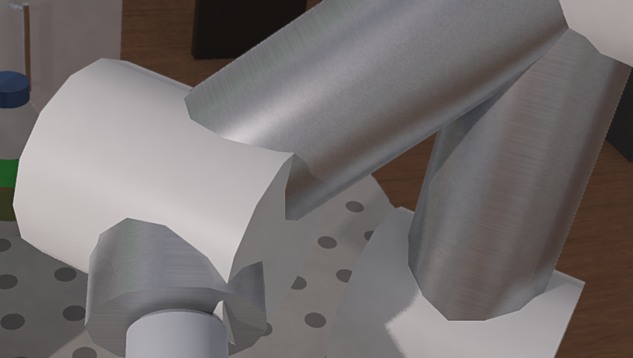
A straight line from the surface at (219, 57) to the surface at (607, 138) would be 1095 mm long.
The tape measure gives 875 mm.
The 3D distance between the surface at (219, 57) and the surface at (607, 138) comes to 875 mm.
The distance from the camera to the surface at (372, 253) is 419 mm.
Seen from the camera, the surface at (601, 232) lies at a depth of 1820 mm.
